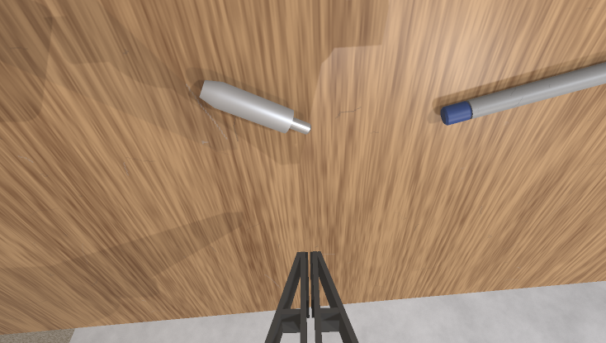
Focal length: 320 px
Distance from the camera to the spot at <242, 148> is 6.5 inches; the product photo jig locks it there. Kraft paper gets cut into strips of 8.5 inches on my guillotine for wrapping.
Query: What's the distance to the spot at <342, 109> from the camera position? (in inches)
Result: around 6 inches
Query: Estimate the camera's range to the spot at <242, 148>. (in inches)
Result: 6.5 inches
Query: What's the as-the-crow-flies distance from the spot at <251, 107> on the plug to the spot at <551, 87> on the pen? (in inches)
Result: around 5.2 inches
